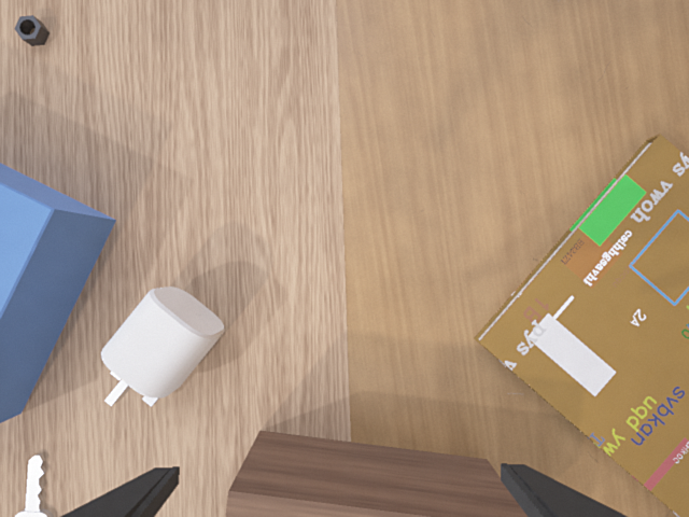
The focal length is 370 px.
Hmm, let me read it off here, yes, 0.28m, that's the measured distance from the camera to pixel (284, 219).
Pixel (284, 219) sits 0.28m from the camera.
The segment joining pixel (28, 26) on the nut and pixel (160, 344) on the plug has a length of 0.26m.
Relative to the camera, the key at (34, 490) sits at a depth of 0.28m.
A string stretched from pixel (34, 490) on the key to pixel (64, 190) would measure 0.22m.
